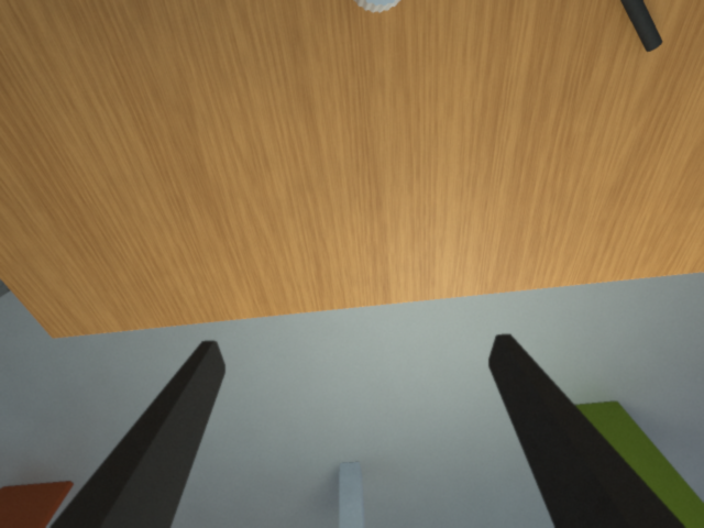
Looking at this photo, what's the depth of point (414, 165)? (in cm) 19.2 cm from the camera.
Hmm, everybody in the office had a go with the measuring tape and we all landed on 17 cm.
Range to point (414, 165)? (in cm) It's 17 cm, as stated.
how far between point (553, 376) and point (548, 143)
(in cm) 122.9 cm
